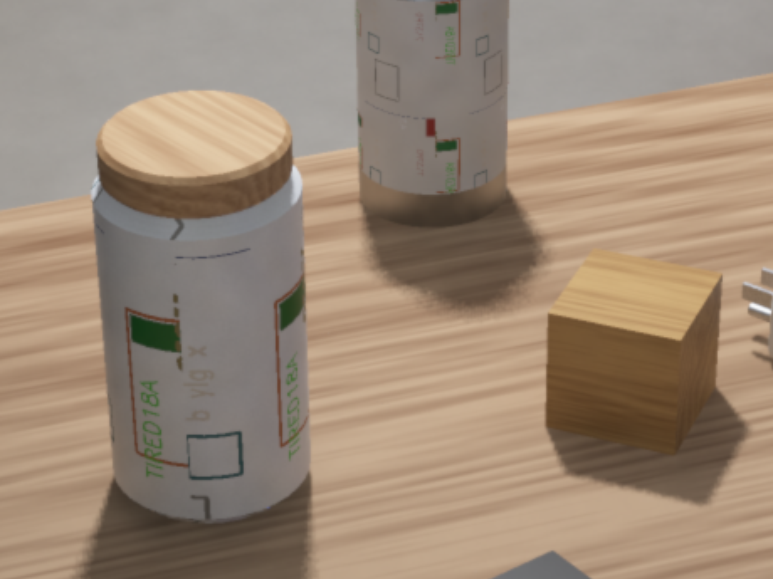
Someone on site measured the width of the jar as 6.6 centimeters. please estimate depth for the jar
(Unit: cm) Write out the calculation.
True size ≈ 6.6 cm, as given
Edges: (101, 311), (305, 302)
Size in the image = √((305 - 101)² + (311 - 302)²) = 204 px
Focal length ≈ 2750 px
Depth = focal length × true size / size in the image = 2750 × 6.6 / 204 = 89.0 cm
